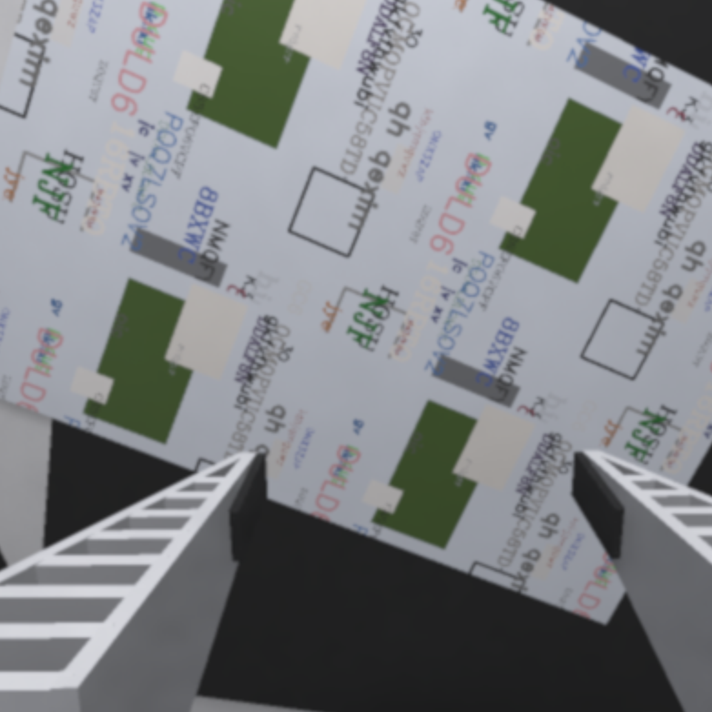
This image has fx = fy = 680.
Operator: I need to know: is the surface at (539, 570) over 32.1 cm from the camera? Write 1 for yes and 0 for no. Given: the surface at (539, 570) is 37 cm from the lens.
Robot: 1
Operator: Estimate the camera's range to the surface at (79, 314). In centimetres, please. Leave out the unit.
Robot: 34
